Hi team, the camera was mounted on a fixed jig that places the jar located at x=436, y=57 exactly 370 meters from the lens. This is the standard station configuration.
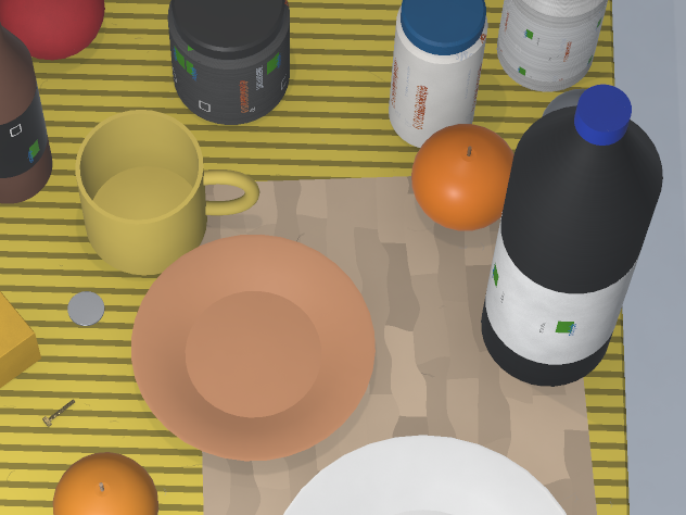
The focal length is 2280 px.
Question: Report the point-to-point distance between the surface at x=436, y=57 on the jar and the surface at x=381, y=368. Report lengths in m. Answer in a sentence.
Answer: It's about 0.21 meters.

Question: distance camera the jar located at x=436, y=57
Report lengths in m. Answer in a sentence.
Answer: 370 meters can't be right. It looks like about 1.48 meters.

